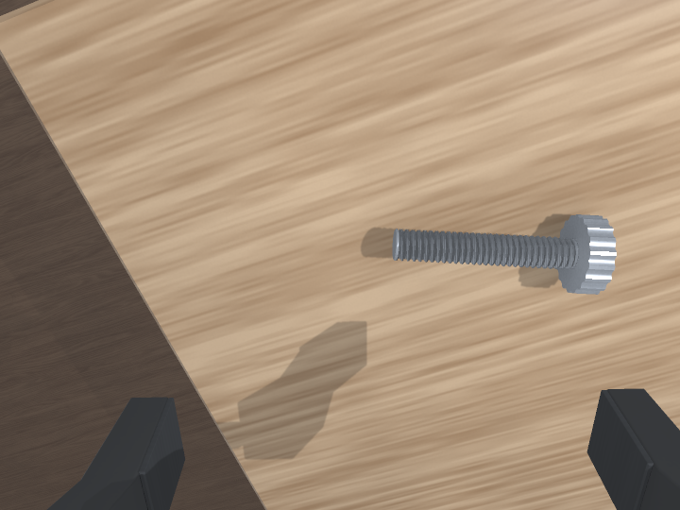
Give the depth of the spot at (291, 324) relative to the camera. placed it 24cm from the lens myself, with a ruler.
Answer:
No need to estimate: it's 24cm.
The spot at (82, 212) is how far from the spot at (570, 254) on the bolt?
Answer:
Straight line: 107cm.
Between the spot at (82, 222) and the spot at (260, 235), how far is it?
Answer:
I get 101cm.
